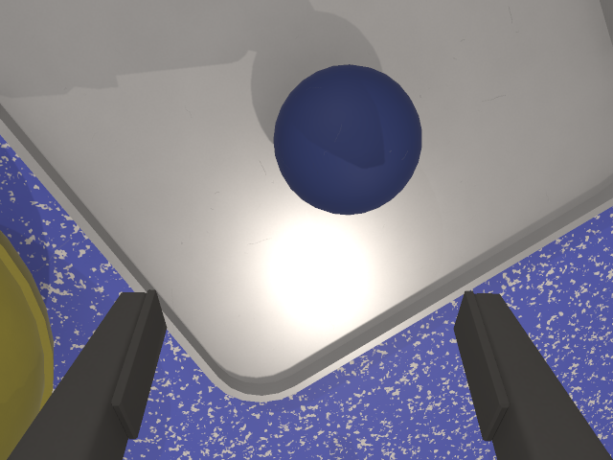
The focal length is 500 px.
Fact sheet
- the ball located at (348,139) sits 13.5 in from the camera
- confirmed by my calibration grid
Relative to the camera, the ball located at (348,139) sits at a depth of 13.5 in.
